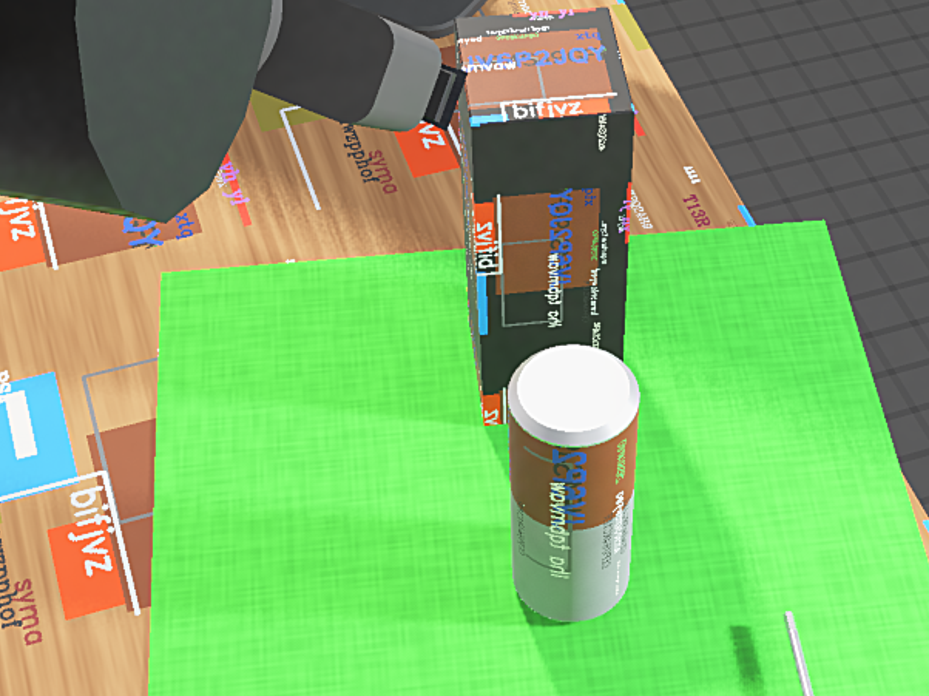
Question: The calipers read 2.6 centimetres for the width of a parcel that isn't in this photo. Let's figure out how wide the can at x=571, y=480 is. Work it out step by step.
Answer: Depth: about 75.2 cm
Edges: (510, 483), (633, 483)
Span in the image = 633 - 510 = 123 px
Focal length: about 1820 px
True span = depth * span in the image / focal length = 75.2 * 123 / 1820 = 5.1 cm
